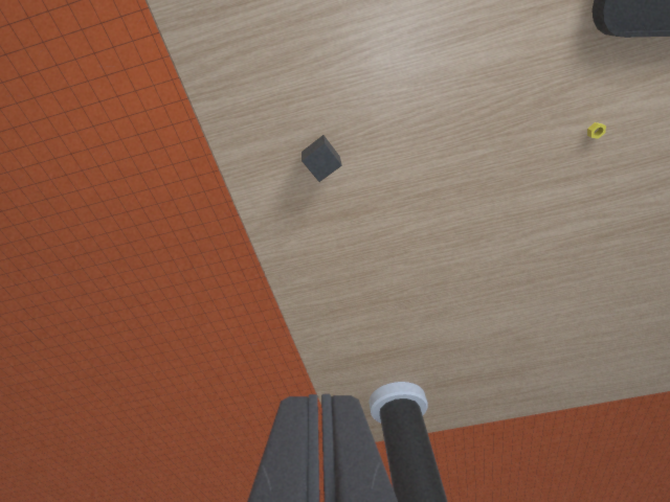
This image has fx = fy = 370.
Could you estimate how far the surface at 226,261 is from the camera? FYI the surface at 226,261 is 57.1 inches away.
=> 57.1 inches
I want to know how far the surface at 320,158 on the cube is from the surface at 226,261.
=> Approximately 46.3 inches
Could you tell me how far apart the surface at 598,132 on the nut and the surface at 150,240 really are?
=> Approximately 54.2 inches
